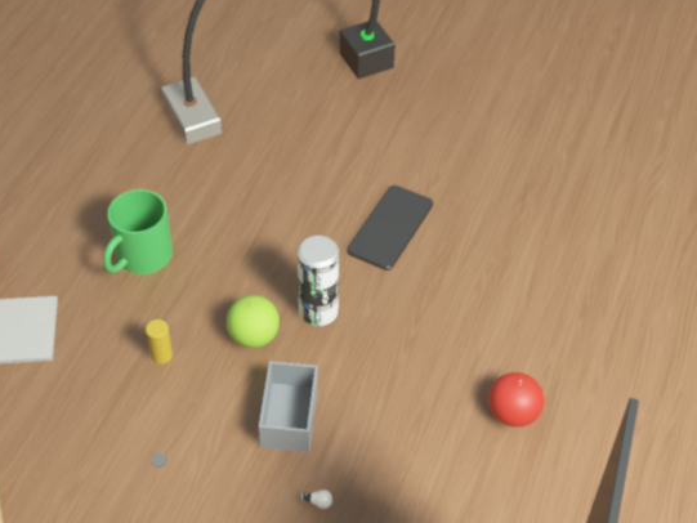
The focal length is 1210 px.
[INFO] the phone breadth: 7 centimetres.
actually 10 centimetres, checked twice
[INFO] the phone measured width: 10 centimetres.
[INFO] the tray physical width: 9 centimetres.
